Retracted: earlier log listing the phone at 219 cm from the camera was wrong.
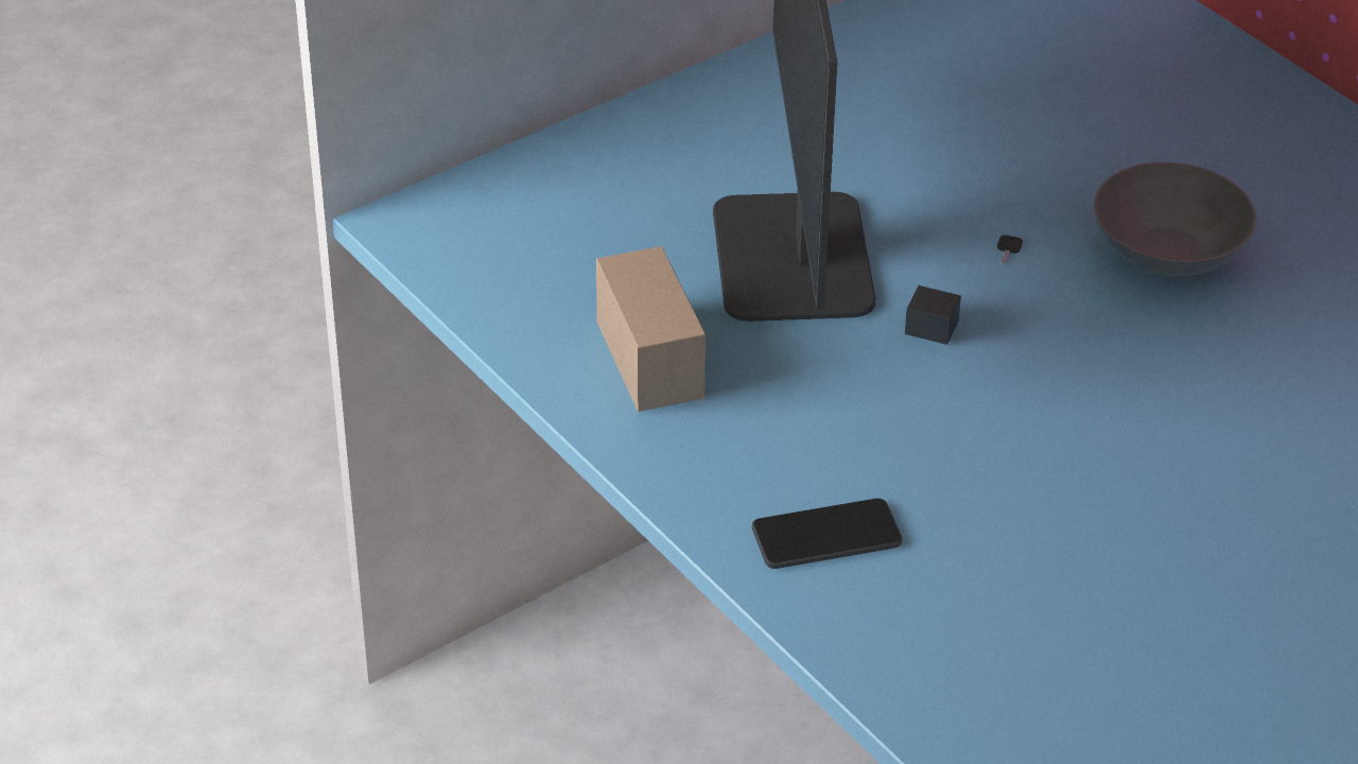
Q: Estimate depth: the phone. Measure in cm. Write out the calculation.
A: Actual span ~ 14.5 cm
Edges: (758, 545), (895, 521)
Span in the image = sqrt((895 - 758)**2 + (545 - 521)**2) = 139 px
Focal length ~ 2860 px
Distance = focal length * actual span / span in the image = 2860 * 14.5 / 139 = 298.3 cm
